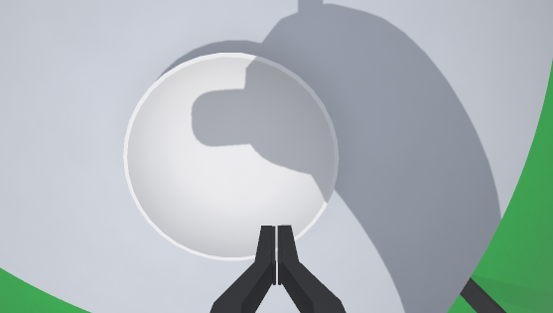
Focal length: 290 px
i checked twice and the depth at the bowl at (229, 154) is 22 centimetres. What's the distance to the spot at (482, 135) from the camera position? The depth is 24.9 centimetres.
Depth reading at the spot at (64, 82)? The depth is 19.1 centimetres.
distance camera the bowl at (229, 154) I'll go with the given 22 centimetres.
